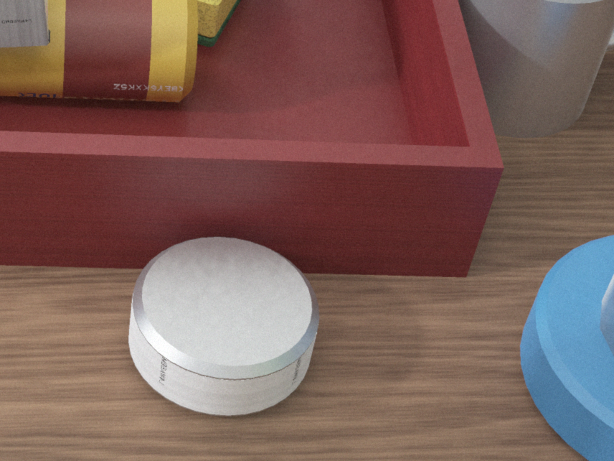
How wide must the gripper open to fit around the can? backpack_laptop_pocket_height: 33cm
That'd be about 8.3cm.
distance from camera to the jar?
I'd estimate 75.6cm.
